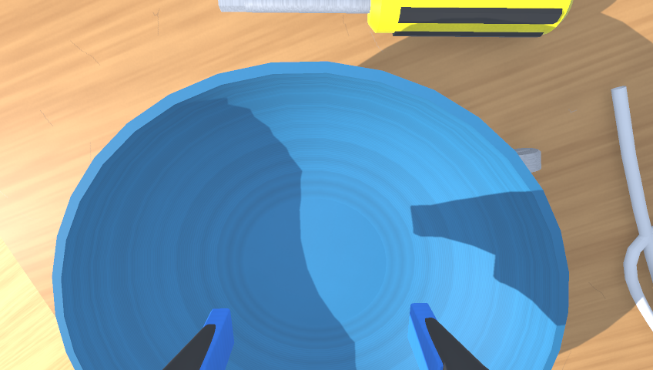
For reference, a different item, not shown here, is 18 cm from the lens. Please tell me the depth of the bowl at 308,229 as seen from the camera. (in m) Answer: Close to 0.139 m.
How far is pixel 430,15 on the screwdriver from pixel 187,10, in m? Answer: I get 0.098 m.
